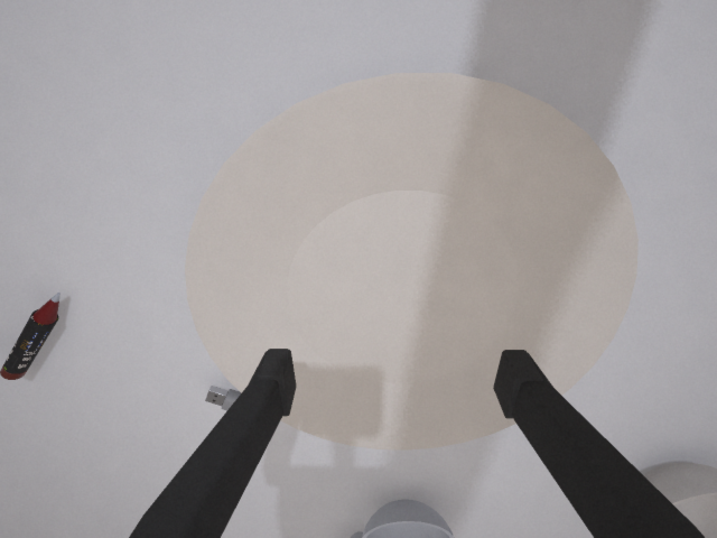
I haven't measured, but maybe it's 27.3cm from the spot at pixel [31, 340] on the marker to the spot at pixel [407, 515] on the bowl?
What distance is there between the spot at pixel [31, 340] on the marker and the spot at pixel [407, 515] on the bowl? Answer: 28.8cm
